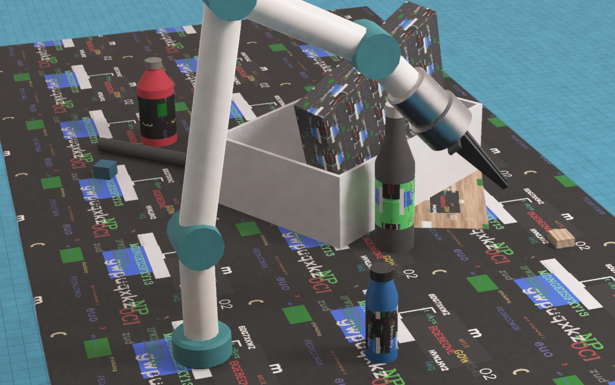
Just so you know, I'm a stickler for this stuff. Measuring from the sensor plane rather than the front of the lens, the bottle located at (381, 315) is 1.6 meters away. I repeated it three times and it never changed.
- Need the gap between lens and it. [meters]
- It's 1.6 meters away.
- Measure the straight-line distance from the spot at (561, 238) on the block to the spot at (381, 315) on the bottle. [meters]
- 0.4 meters
